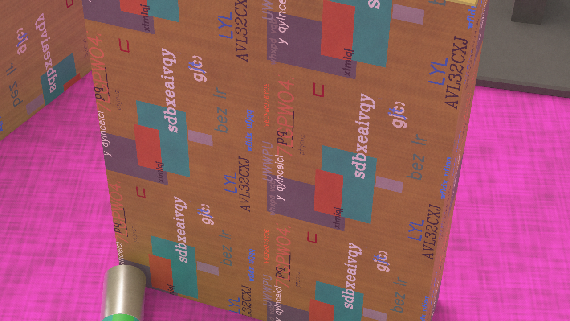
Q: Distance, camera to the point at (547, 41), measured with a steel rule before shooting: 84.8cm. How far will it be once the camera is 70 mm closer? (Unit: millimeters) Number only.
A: 778
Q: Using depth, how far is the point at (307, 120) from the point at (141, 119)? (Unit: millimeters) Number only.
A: 98
